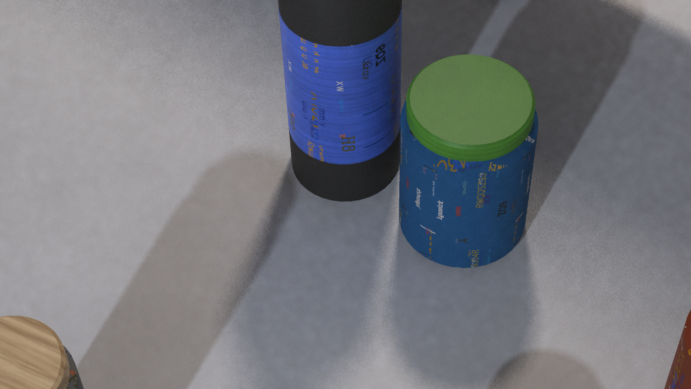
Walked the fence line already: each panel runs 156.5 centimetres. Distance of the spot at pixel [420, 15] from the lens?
It's 103.1 centimetres away.

